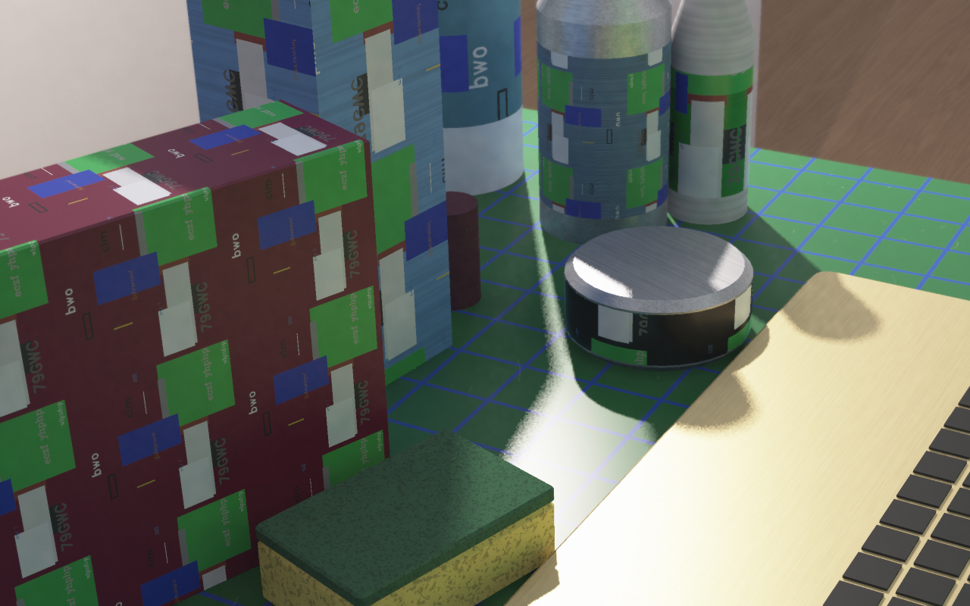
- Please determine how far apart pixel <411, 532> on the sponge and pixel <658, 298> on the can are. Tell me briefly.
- 0.195 meters or so.
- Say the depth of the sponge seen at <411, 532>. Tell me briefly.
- Roughly 0.583 meters.
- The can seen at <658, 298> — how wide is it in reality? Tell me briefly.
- Something like 0.083 meters.
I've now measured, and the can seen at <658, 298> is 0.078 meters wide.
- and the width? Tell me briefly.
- 0.078 meters
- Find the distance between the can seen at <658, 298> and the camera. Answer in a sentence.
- It's 0.687 meters away.
